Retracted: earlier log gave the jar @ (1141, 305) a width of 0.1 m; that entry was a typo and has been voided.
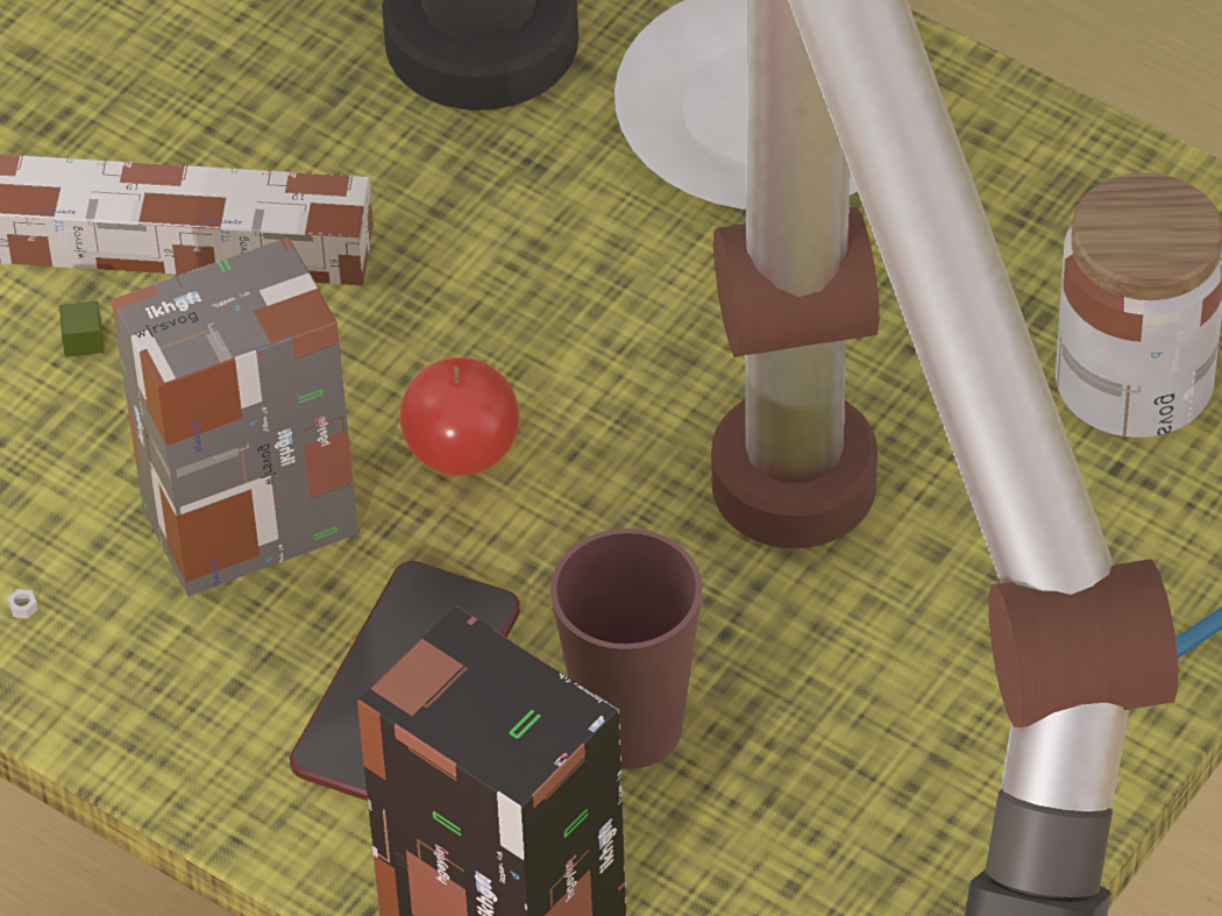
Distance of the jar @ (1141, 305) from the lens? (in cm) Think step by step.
Physical size ≈ 8.3 cm
Edge pixels: (1060, 299), (1221, 310)
Size in the image = √((1221 − 1060)² + (310 − 299)²) = 161 px
Focal length ≈ 5150 px
Distance = focal length × physical size ÷ size in the image = 5150 × 8.3 ÷ 161 = 265.5 cm
